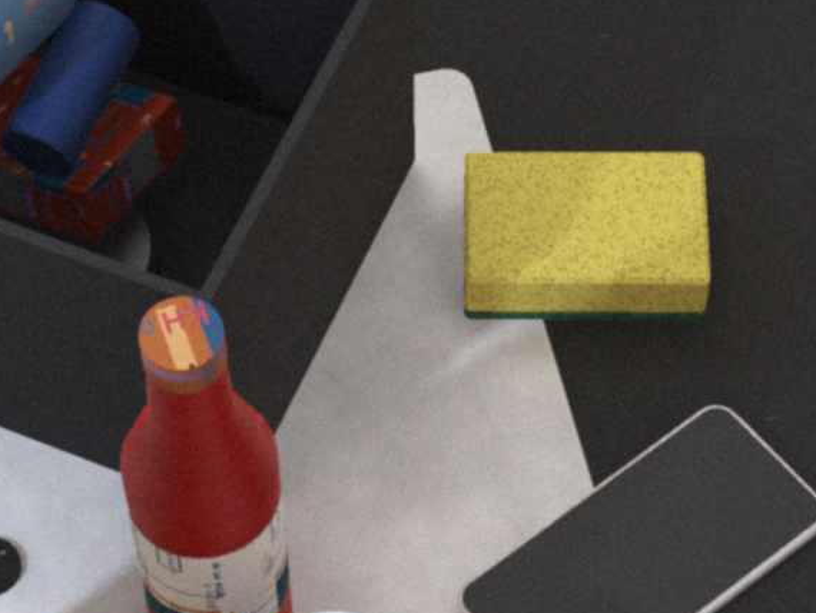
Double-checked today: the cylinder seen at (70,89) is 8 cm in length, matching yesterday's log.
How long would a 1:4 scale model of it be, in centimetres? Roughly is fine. 2 cm
